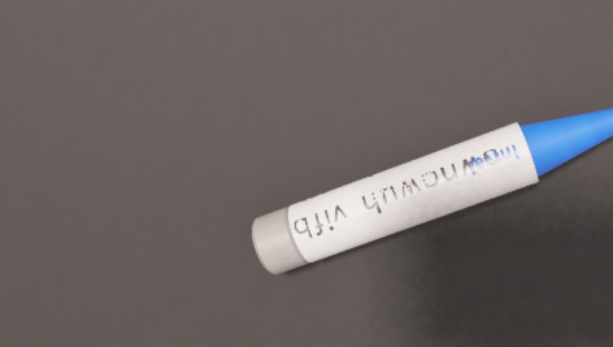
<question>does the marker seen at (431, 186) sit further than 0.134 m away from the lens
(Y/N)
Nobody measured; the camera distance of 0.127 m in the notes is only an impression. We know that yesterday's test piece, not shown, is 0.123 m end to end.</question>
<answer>Y</answer>
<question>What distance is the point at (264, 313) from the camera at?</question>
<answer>0.193 m</answer>
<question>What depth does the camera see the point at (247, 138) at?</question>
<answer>0.183 m</answer>
